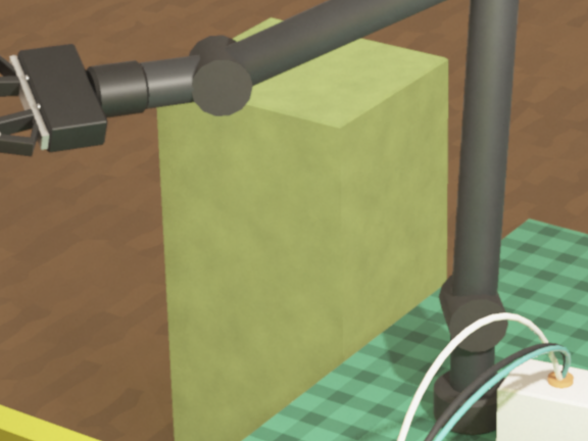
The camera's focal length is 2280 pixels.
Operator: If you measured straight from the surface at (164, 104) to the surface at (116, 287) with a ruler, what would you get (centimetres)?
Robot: 241 centimeters
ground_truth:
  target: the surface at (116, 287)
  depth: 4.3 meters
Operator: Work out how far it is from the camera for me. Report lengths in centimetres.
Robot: 430 centimeters from the camera.
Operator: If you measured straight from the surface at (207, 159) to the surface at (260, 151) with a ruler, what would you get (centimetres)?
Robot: 11 centimeters
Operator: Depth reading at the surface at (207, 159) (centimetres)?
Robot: The camera is 350 centimeters from the surface at (207, 159).
